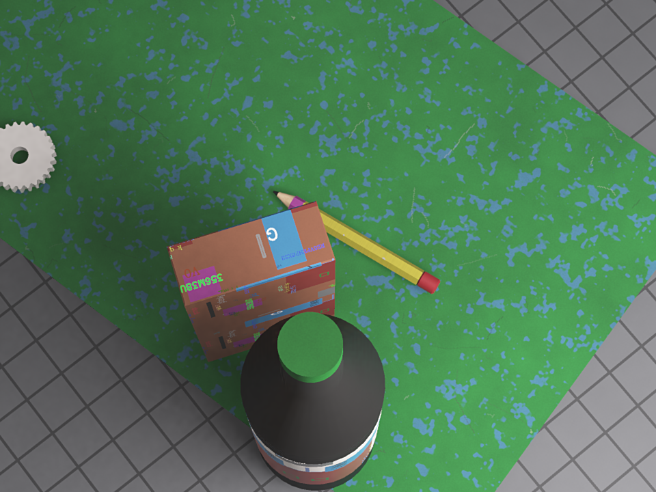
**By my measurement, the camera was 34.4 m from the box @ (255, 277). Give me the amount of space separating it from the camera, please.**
34.4 m can't be right. It looks like about 34.4 inches.

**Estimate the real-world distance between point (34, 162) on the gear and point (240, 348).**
Approx. 7.3 inches

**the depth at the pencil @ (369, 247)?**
Approx. 41.3 inches

